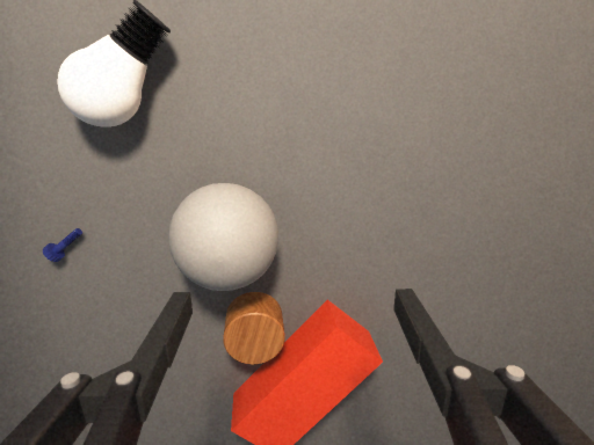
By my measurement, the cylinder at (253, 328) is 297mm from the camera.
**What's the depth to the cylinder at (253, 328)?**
297mm

